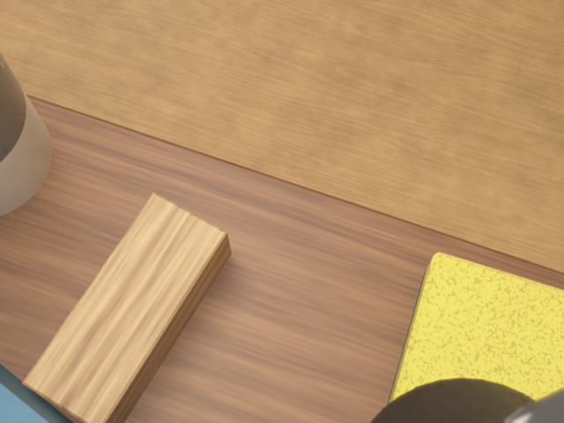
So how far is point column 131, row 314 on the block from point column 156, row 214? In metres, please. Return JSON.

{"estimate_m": 0.042}

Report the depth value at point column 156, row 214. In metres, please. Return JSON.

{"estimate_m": 0.332}

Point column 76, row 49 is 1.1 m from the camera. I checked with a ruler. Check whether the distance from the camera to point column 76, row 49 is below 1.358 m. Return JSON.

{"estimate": true}

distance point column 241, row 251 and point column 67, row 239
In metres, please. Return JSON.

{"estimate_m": 0.077}

